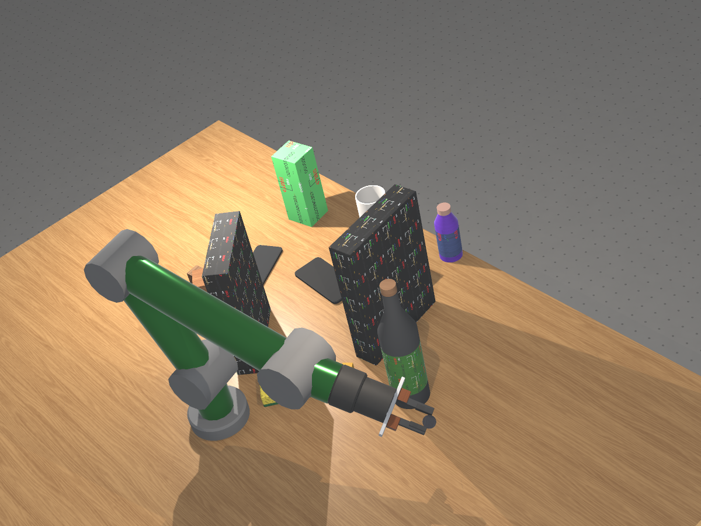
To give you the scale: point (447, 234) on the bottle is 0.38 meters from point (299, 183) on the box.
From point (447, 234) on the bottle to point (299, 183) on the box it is 0.38 meters.
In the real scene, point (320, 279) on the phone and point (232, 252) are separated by 0.35 meters, point to point.
